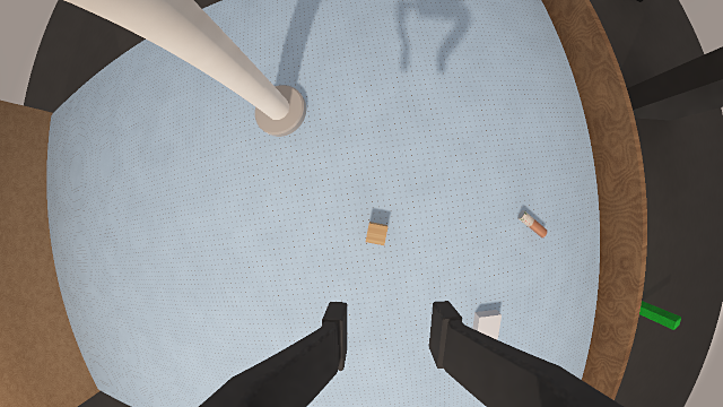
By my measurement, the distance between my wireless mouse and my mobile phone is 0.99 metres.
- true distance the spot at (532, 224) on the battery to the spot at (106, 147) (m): 0.977
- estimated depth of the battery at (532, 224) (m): 0.398
